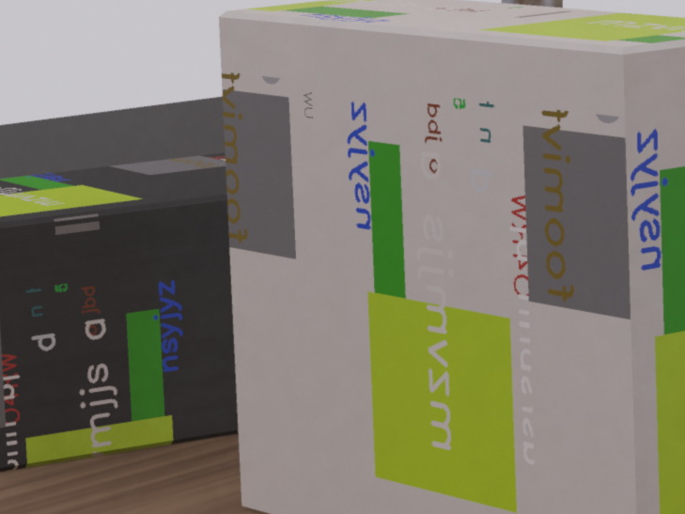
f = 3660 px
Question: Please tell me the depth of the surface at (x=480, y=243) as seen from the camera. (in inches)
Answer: 18.2

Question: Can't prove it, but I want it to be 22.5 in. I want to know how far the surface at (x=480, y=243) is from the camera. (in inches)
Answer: 18.2

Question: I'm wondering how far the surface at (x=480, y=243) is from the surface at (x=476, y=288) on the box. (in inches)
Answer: 0.2

